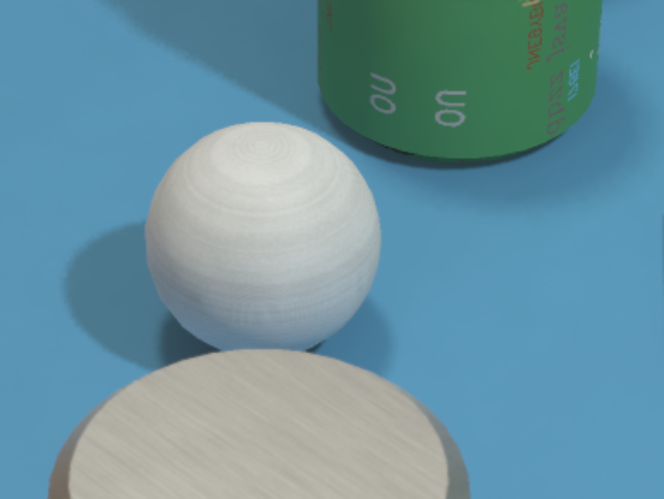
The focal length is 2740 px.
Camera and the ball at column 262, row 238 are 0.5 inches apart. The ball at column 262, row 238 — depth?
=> I think there's been a mix-up: it looks like 24.8 inches, not 0.5 inches.
